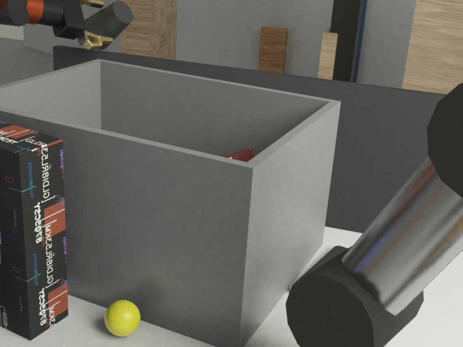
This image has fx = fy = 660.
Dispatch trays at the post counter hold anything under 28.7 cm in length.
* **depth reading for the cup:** 130.6 cm
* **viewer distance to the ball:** 71.8 cm
